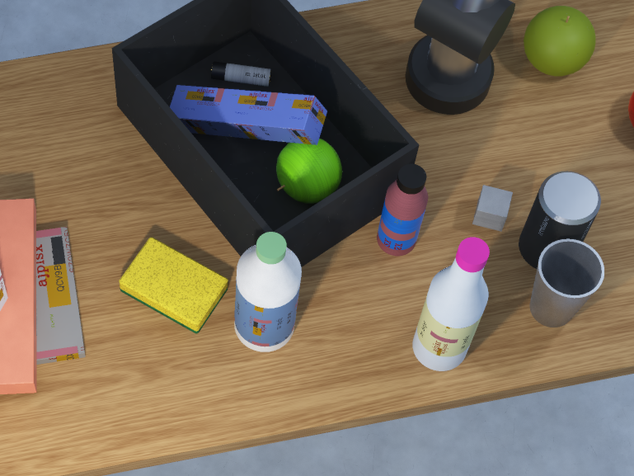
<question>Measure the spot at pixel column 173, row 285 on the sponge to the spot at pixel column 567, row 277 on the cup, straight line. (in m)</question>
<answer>approx. 0.44 meters</answer>
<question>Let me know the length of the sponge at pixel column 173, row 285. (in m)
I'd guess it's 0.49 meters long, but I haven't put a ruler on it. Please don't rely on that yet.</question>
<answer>approx. 0.11 meters</answer>
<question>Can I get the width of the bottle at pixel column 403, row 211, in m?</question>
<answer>approx. 0.04 meters</answer>
